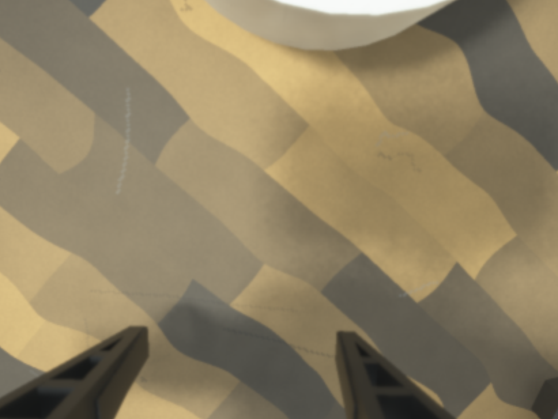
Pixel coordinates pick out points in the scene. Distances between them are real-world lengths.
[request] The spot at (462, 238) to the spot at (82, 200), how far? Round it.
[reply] 4 inches.
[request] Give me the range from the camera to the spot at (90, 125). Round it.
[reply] 5 inches.
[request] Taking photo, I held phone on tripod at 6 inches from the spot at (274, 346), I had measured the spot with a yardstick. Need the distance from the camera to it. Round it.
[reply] 6 inches.
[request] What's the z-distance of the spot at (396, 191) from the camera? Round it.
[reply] 6 inches.
